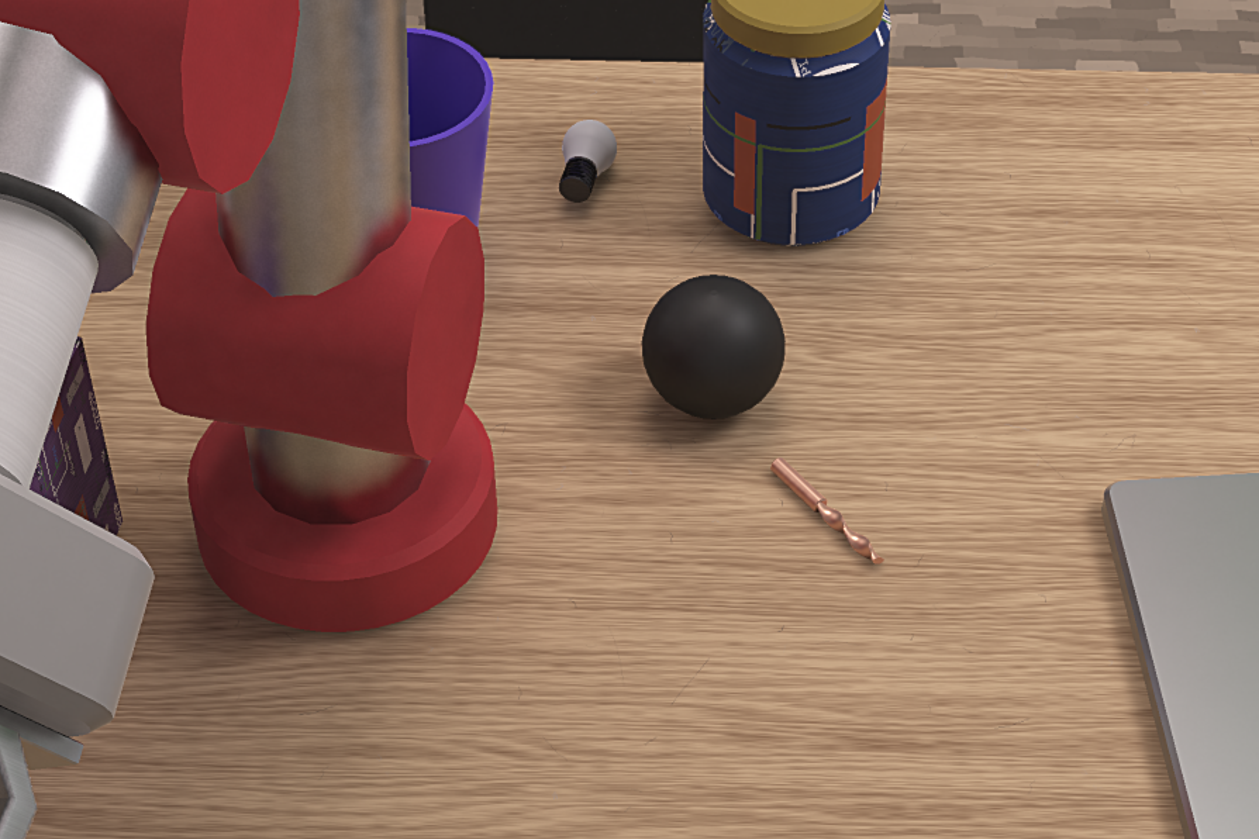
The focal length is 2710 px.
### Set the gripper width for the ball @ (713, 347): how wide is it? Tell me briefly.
The ball @ (713, 347) measures 2.1in across.

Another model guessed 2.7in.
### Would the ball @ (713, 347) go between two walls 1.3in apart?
No.

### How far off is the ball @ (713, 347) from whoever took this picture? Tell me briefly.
Along the camera's viewing axis, the ball @ (713, 347) is 39.7in out.

